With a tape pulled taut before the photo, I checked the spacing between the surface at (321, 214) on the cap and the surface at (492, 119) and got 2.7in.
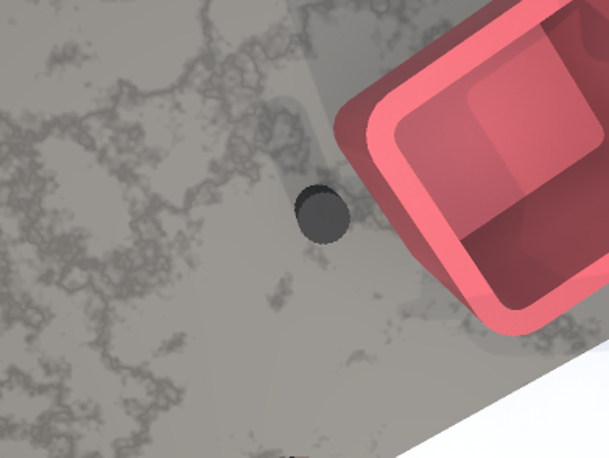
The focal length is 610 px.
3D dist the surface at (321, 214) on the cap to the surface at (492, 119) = 2.7in
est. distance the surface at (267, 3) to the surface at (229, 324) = 4.3in
